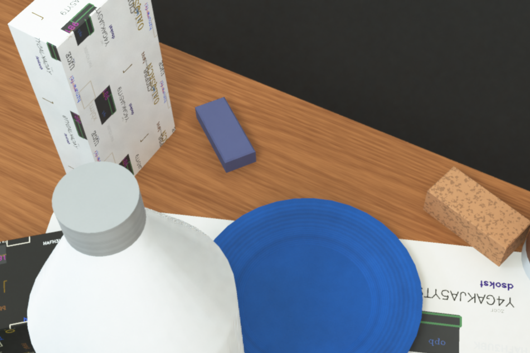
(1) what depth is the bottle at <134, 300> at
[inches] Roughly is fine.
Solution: 12
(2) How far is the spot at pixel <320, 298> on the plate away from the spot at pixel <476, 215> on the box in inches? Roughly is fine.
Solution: 5
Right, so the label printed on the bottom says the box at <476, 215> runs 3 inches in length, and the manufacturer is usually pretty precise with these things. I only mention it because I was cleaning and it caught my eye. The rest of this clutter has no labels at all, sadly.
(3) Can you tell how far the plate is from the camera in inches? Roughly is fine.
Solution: 24
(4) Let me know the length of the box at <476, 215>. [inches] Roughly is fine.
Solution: 3
